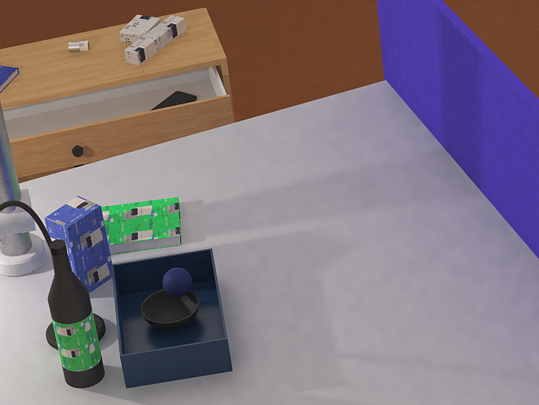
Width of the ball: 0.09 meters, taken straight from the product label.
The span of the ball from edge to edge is 0.09 meters.
